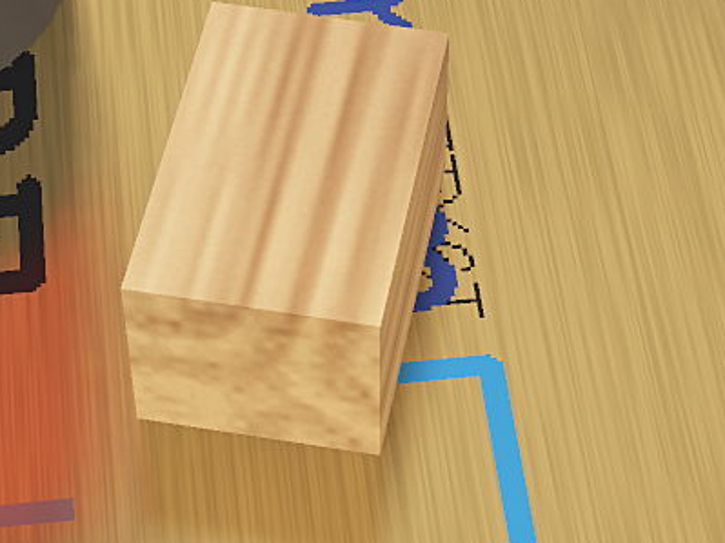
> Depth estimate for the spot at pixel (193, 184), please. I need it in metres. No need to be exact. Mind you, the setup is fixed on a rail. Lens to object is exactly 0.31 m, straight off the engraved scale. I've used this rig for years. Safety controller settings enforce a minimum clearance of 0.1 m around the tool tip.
0.31
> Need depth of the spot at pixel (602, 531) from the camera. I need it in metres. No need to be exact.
0.31
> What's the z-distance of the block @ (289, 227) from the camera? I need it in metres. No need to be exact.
0.31
